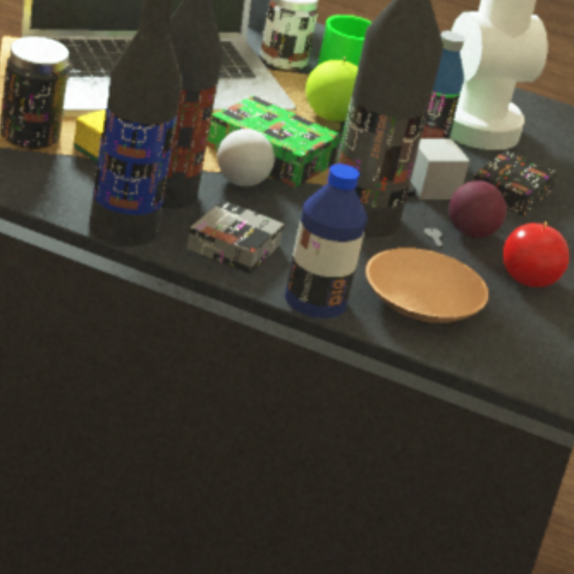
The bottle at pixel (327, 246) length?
0.17 meters
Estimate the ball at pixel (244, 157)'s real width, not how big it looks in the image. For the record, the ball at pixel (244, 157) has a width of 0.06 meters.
0.06 meters
